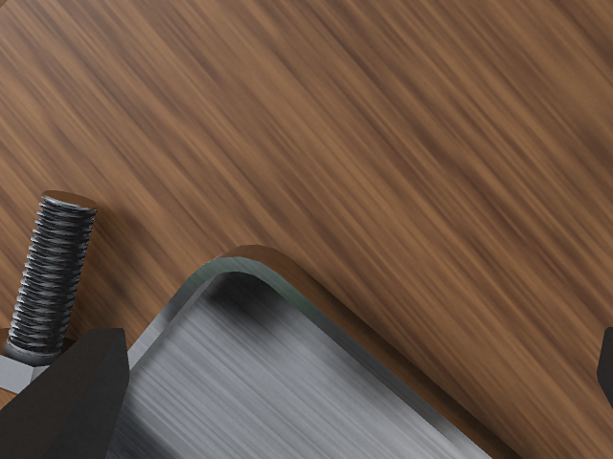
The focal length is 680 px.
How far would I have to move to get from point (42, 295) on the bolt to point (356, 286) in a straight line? Straight line: 0.066 m.
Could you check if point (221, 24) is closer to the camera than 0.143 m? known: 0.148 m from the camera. No
